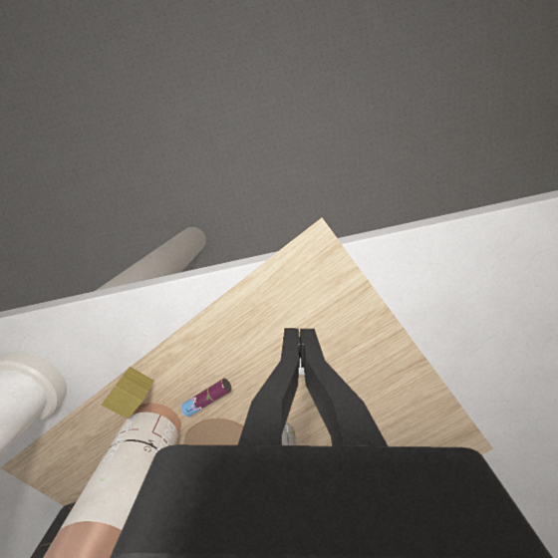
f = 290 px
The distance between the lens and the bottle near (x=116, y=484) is 10.9 in.
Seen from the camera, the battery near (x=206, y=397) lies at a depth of 13.6 in.
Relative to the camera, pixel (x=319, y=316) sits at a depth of 12.9 in.
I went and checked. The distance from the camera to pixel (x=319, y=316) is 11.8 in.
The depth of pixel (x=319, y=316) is 11.8 in.
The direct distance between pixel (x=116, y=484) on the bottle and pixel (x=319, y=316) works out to 9.3 in.
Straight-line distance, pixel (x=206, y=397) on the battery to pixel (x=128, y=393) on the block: 3.1 in.
